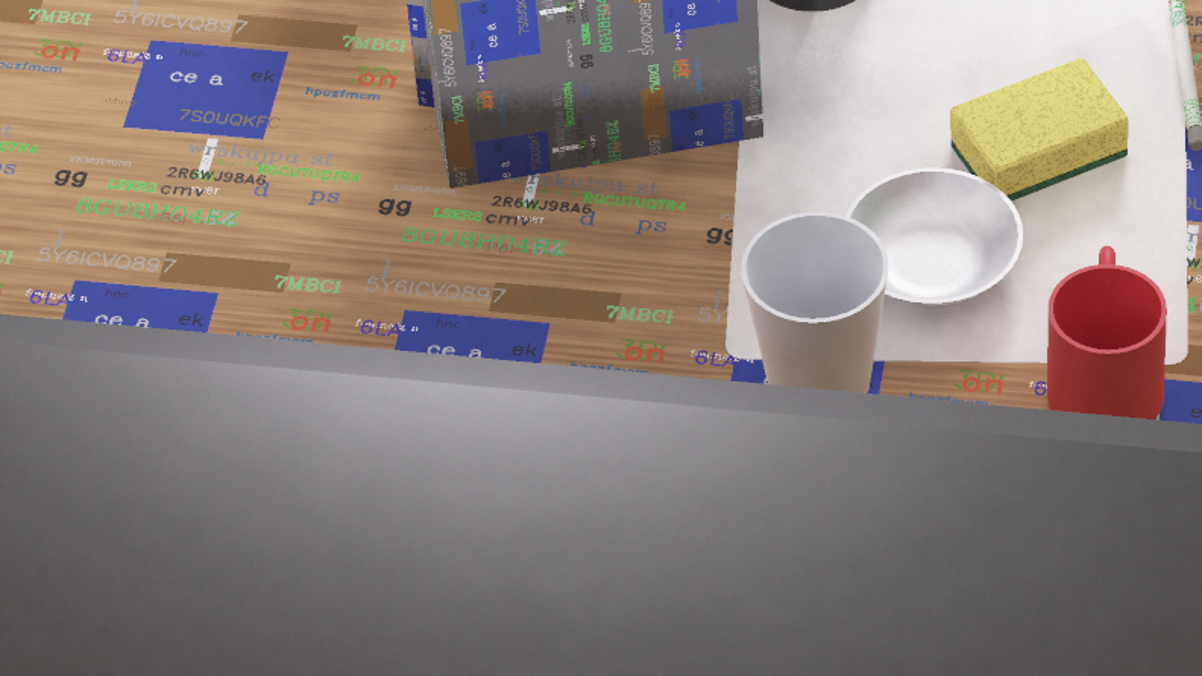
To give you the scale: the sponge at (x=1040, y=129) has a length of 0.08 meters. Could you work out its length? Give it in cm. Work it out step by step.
Real size ≈ 8.0 cm (given)
So the length is 8.0 cm.
